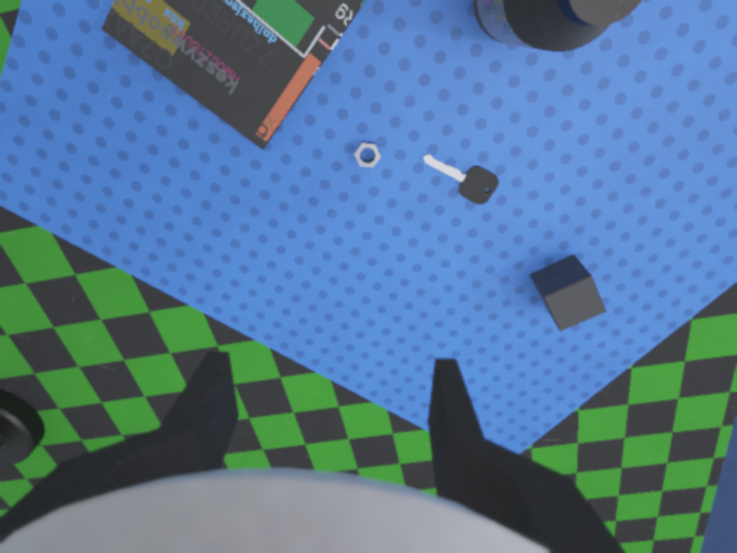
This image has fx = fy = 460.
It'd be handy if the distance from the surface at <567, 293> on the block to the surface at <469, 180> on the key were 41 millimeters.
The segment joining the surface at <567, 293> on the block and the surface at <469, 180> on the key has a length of 109 millimeters.
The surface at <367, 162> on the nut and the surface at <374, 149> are 12 millimeters apart.
